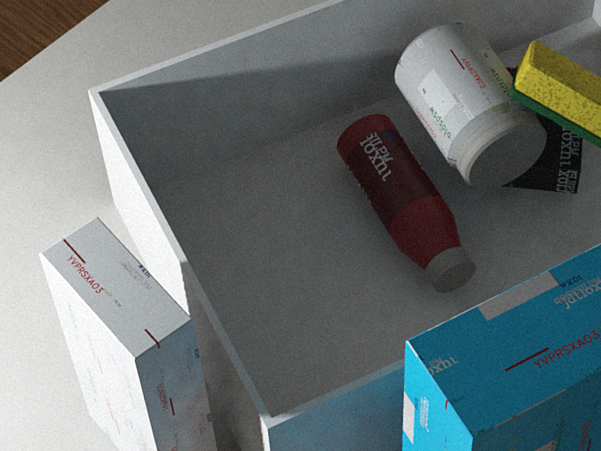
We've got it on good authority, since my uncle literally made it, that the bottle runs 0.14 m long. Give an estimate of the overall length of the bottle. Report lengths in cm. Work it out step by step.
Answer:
Actual size ≈ 14.0 cm (given)
So the length is 14.0 cm.
